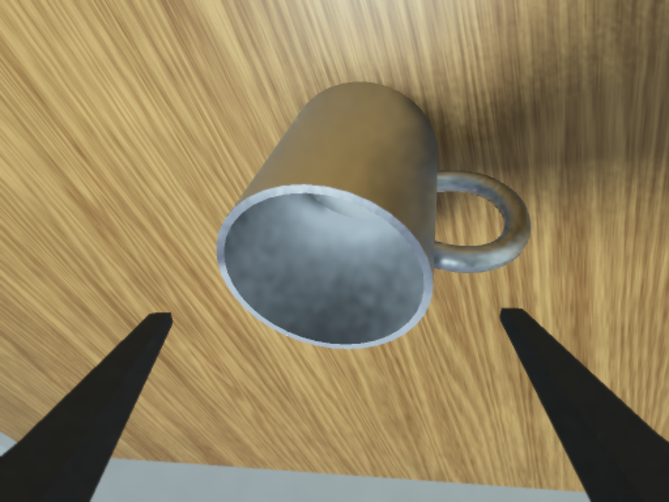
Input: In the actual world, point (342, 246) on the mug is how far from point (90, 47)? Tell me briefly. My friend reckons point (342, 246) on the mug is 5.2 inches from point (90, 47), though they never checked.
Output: Roughly 6.6 inches.
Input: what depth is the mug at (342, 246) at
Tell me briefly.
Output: 8.7 inches from the camera.
